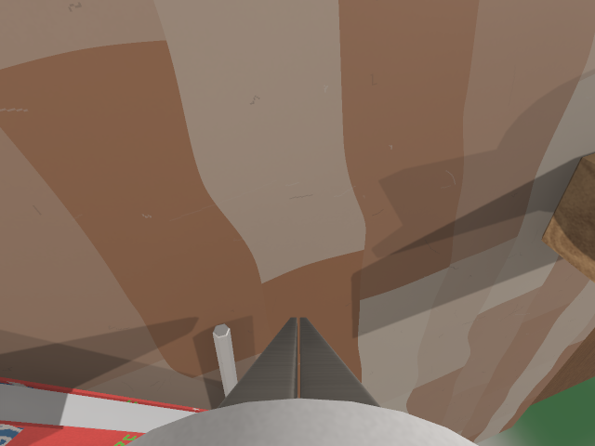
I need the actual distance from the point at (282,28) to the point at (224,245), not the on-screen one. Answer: 5.7 centimeters
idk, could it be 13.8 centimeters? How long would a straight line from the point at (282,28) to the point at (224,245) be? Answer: 5.7 centimeters
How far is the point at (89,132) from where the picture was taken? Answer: 7 centimeters
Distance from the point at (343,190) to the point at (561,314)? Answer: 21 centimeters
